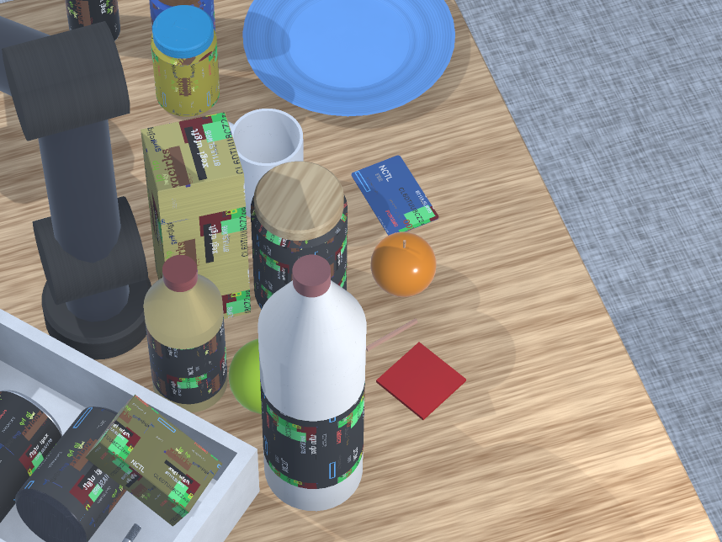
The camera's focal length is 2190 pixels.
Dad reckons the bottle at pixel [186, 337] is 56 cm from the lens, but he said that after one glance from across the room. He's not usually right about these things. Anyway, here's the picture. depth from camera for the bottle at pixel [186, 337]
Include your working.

Real size ≈ 6.7 cm
Endpoints: (147, 336), (224, 330)
Apparent size = √((224 - 147)² + (336 - 330)²) = 77 px
Depth = focal length × real size / apparent size = 2190 × 6.7 / 77 = 190.6 cm
